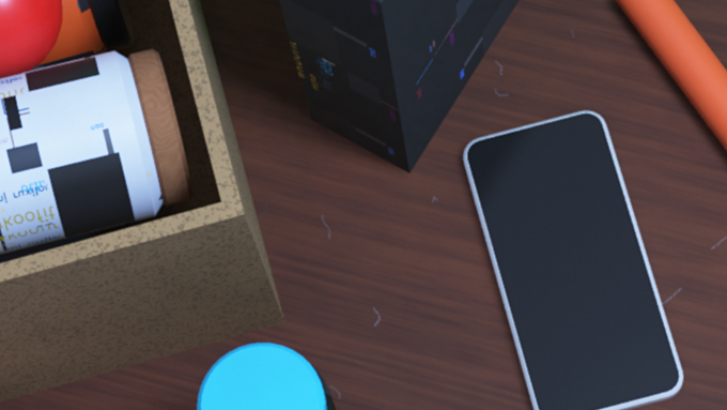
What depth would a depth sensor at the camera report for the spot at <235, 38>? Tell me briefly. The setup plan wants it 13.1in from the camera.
I'd say 50.9in.
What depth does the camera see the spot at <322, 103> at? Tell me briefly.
Depth: 48.6in.
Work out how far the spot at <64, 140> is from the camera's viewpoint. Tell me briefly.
Depth: 43.5in.
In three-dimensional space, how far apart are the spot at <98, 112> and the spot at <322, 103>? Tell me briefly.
Somewhere around 6.4in.
